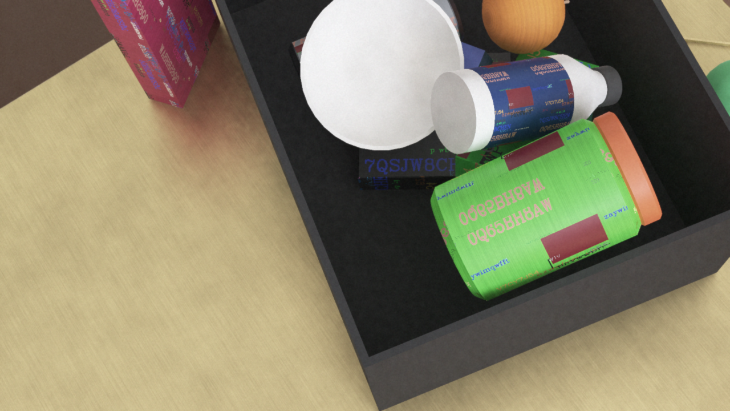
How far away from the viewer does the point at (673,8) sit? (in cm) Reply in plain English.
It's about 95.2 cm away.
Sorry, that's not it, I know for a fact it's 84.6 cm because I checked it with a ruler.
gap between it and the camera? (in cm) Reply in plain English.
According to the information above, 84.6 cm.
